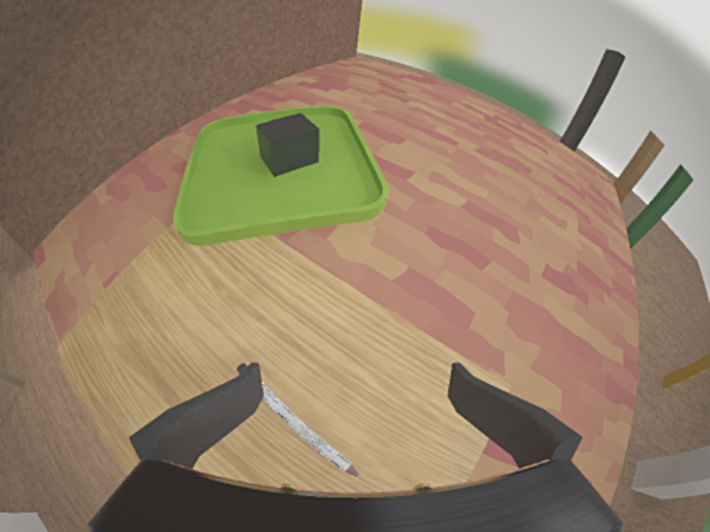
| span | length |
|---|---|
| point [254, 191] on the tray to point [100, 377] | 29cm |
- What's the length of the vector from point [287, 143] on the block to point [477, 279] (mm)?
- Around 282mm.
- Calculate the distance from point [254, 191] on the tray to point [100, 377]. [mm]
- 290mm.
